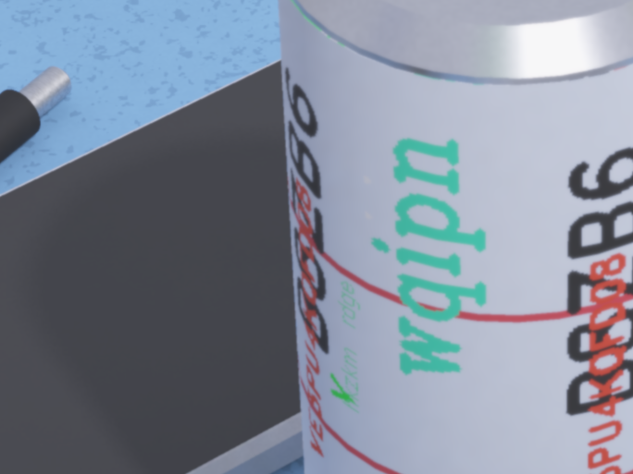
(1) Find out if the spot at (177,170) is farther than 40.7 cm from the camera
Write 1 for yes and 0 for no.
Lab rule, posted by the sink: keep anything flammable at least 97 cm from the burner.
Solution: 1.
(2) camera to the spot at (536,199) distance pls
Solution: 39.9 cm.
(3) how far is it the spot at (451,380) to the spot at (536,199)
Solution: 2.9 cm.
